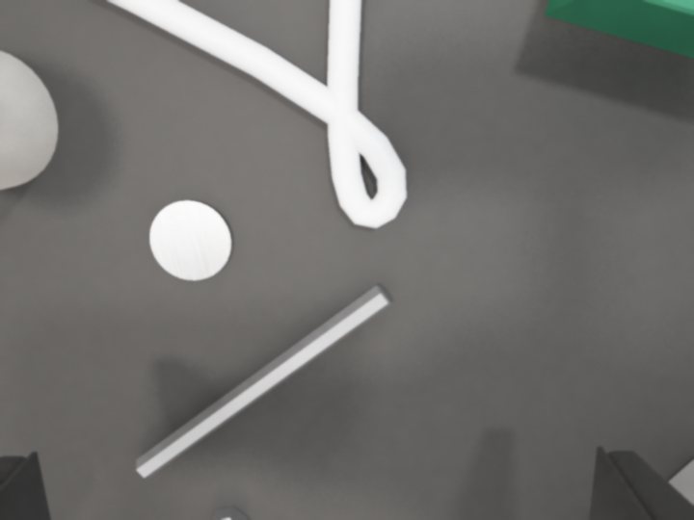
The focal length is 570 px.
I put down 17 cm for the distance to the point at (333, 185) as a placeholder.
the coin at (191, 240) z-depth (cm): 14.3
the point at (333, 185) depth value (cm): 14
